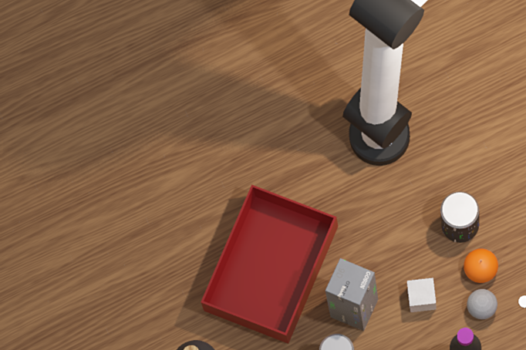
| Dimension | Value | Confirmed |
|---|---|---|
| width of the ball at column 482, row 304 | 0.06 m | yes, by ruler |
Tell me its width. 0.06 m.
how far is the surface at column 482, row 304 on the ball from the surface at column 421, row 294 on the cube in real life 0.13 m.
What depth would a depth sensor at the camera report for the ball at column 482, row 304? 5.87 m.
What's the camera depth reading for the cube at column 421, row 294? 5.88 m.
